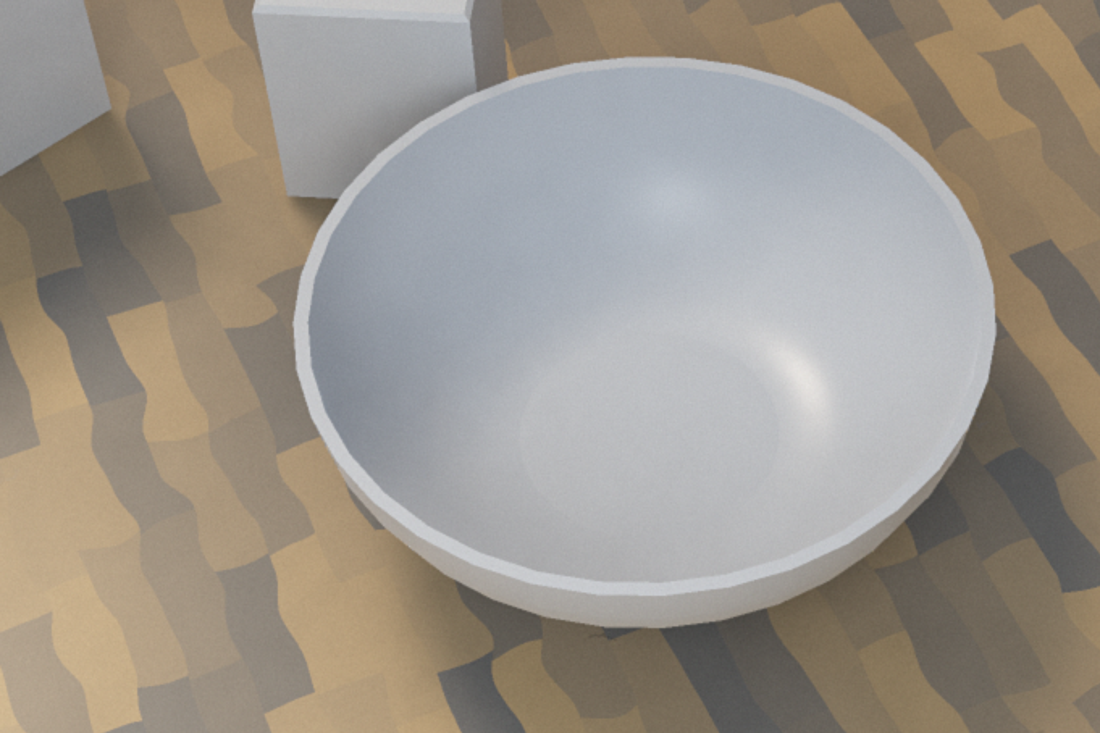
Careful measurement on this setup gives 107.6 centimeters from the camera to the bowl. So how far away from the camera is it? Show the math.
Depth ≈ 107.6 cm (given)
There's nothing to calculate: the depth is 107.6 cm.
